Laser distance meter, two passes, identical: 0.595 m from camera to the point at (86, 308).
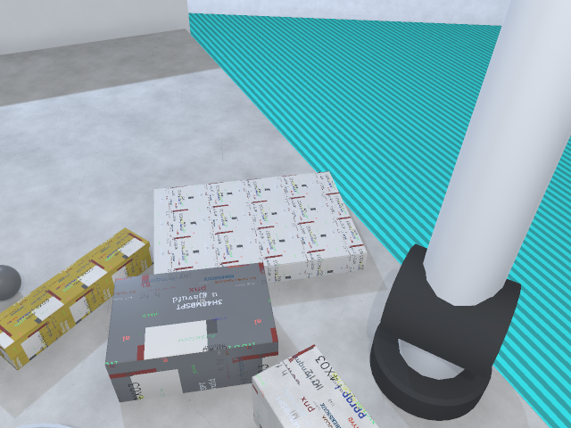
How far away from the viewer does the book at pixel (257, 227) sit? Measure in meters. 0.685 m.
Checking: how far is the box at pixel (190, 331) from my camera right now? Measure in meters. 0.502 m.
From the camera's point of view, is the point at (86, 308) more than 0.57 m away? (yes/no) Yes.
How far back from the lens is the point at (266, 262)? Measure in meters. 0.634 m.
